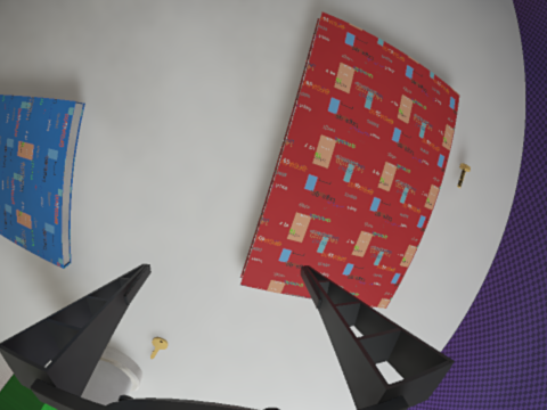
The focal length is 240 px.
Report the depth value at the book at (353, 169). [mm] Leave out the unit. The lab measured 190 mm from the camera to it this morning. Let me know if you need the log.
190
